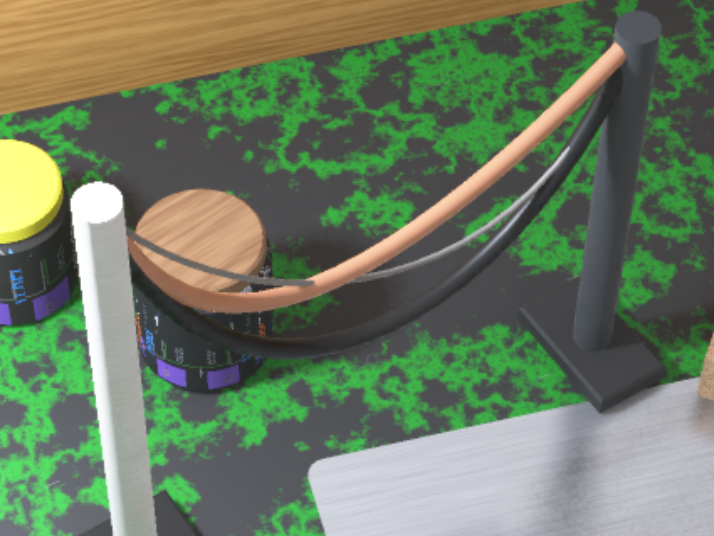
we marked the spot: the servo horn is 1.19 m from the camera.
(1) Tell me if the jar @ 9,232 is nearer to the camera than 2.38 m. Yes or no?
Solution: Yes
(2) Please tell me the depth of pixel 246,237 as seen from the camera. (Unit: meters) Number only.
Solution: 1.52
